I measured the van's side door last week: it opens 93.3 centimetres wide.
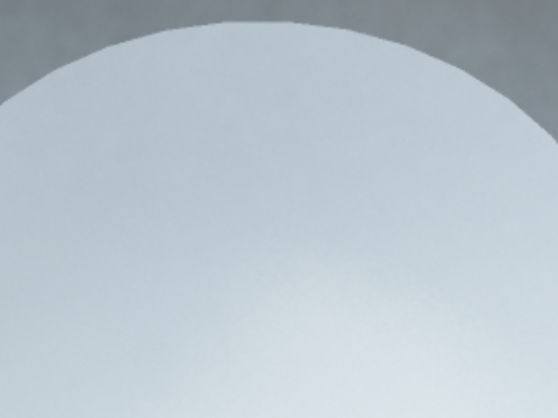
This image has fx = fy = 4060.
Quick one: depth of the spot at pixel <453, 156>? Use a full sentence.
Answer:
Measured from the camera, the spot at pixel <453, 156> is 104.8 centimetres away.
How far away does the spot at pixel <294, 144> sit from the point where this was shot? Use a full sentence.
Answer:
The camera depth at the spot at pixel <294, 144> is 105 centimetres.
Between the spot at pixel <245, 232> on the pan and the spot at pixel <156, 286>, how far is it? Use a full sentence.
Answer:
The segment joining the spot at pixel <245, 232> on the pan and the spot at pixel <156, 286> has a length of 2.8 centimetres.
